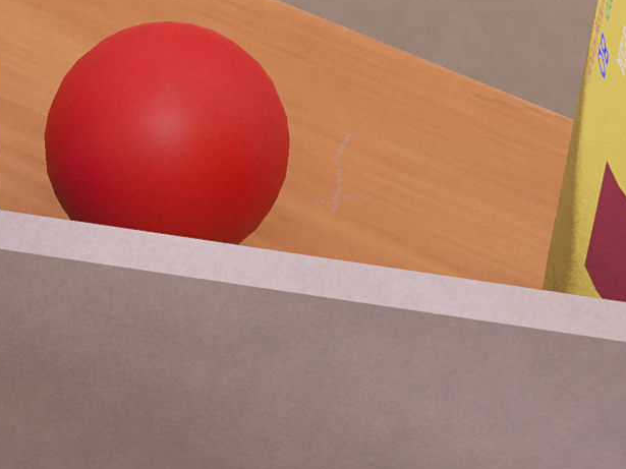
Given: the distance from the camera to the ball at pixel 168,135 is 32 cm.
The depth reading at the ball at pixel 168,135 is 32 cm.
